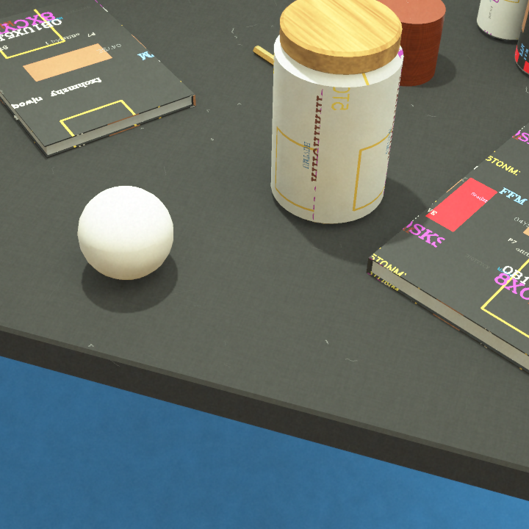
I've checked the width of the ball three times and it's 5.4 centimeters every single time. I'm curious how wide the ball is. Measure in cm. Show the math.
Actual size = 5.4 cm (as stated)
No estimate is needed, so the answer is 5.4 cm.
